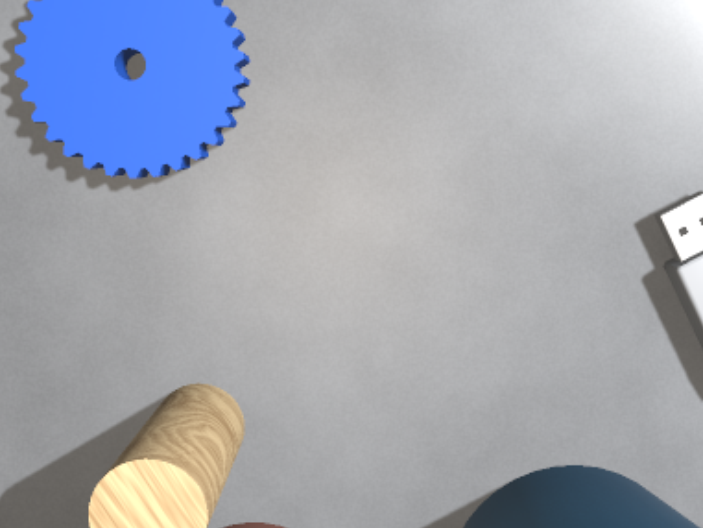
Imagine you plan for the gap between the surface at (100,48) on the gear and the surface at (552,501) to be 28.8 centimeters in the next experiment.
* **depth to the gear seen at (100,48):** 19.3 centimeters.
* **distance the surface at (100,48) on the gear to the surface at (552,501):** 13.6 centimeters.
